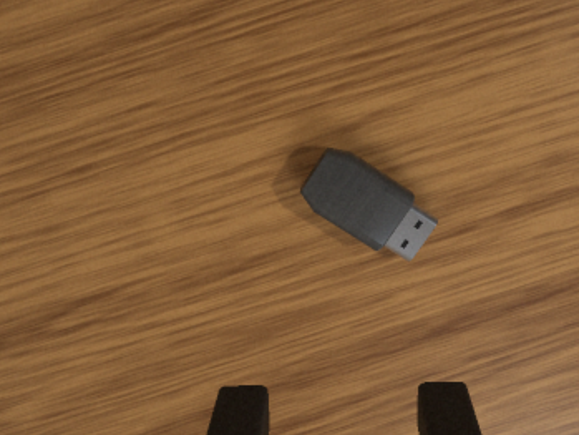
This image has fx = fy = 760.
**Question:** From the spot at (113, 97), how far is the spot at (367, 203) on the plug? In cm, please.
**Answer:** 7.5

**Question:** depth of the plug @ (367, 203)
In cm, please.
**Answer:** 20.5

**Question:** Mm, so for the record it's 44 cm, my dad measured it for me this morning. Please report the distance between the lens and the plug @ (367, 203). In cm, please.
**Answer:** 44

